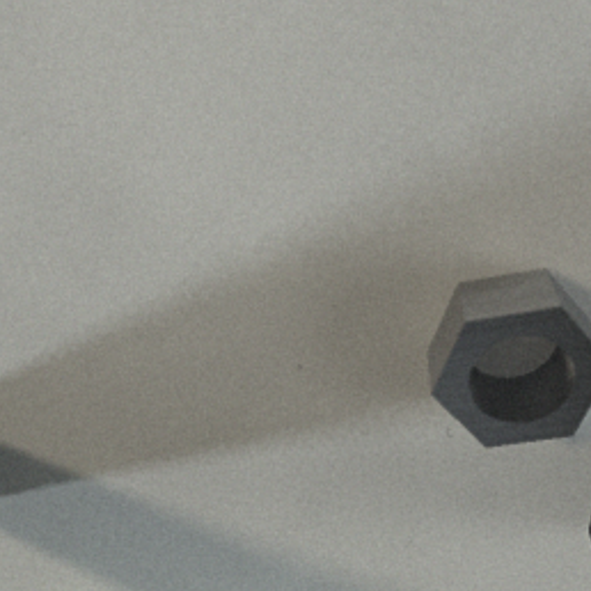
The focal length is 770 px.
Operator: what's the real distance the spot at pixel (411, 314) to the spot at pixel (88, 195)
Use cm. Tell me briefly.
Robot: It comes to 4.4 cm.
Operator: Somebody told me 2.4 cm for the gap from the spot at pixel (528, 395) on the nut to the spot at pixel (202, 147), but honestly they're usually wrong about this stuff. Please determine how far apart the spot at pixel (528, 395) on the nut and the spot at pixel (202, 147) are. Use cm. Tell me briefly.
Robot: It's about 5.2 cm.
